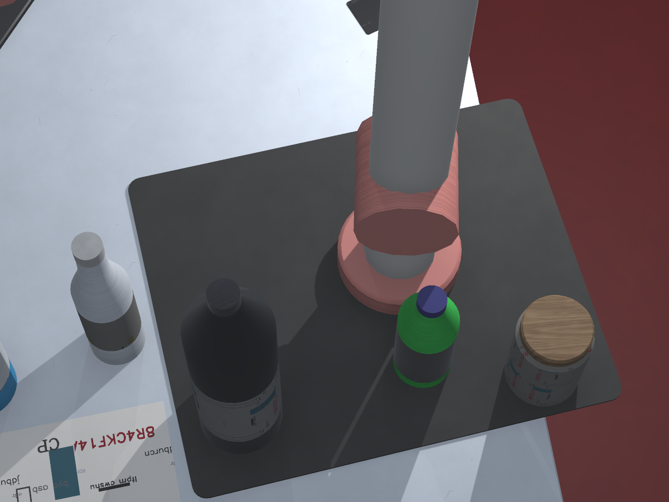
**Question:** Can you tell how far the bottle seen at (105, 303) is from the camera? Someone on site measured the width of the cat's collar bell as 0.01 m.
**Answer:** approximately 1.44 m

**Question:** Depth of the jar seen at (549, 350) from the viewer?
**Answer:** approximately 1.45 m

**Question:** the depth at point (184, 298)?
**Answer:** approximately 1.6 m

